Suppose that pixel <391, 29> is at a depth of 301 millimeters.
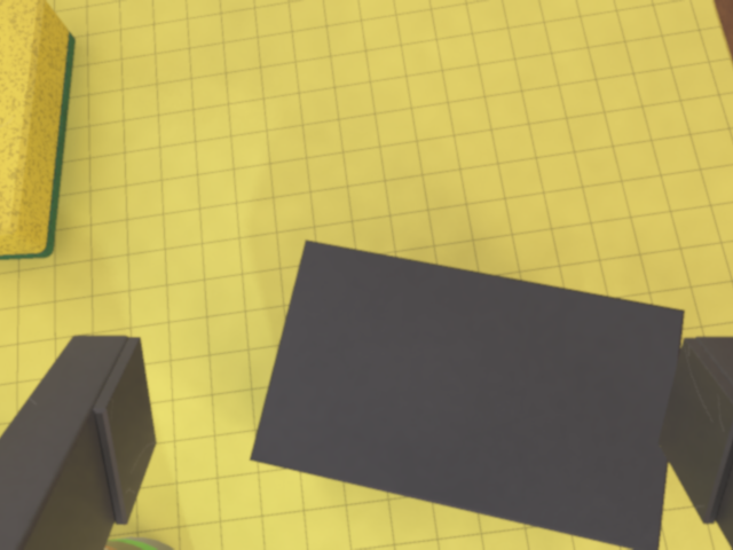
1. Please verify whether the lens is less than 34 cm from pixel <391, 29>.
Yes.
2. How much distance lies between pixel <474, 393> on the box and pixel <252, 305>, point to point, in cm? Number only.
12.4
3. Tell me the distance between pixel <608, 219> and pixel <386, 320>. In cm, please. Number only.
13
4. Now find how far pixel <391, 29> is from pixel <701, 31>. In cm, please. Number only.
12.2
